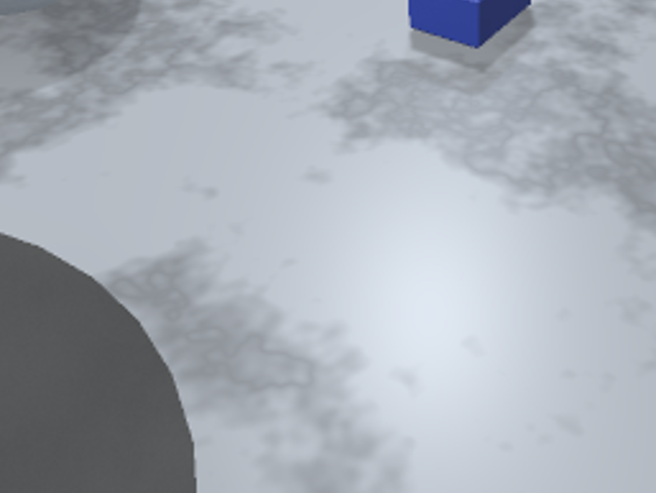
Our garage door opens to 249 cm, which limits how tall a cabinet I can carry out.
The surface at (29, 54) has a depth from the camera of 32.7 cm.
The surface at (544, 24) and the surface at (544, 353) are 16.5 cm apart.
